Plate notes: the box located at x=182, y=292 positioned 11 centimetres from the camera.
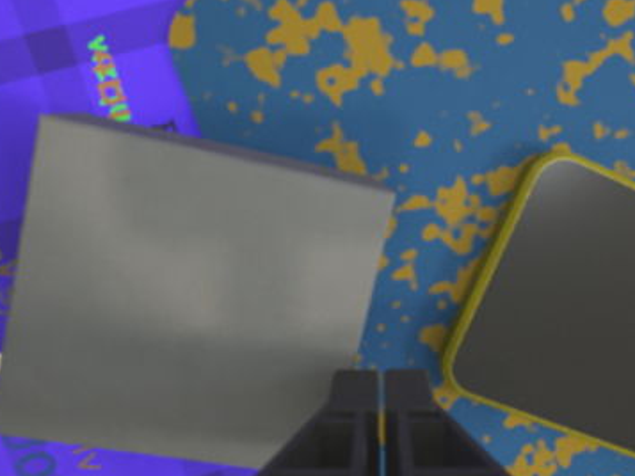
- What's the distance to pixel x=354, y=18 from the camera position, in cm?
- 13 centimetres
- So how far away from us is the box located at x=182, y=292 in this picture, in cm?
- 11 centimetres
